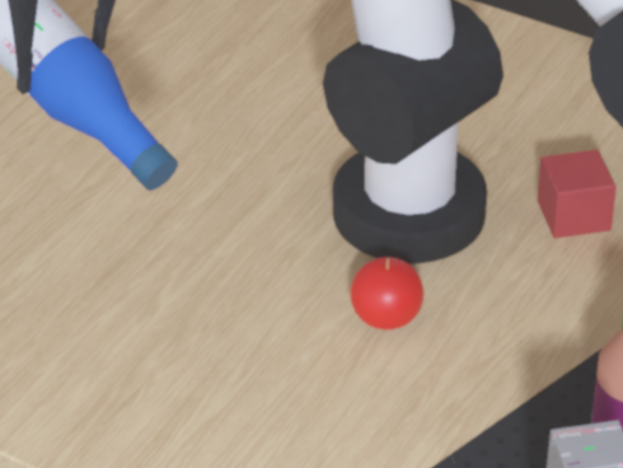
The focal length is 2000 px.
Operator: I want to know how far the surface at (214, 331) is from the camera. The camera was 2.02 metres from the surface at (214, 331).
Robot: 2.02 metres.
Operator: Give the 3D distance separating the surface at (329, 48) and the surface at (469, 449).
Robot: 0.66 metres.
